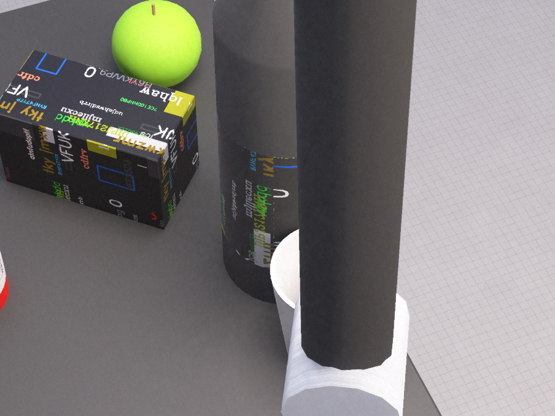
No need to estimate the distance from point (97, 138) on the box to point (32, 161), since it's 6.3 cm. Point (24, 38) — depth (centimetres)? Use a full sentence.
Point (24, 38) has a depth from the camera of 104.3 centimetres.
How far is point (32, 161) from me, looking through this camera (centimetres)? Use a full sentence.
The distance between the lens and point (32, 161) is 92.8 centimetres.
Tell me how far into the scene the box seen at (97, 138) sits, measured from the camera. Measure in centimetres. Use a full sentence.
The camera is separated from the box seen at (97, 138) by 88.9 centimetres.
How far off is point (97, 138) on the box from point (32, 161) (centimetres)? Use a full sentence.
The direct distance between point (97, 138) on the box and point (32, 161) works out to 6.3 centimetres.
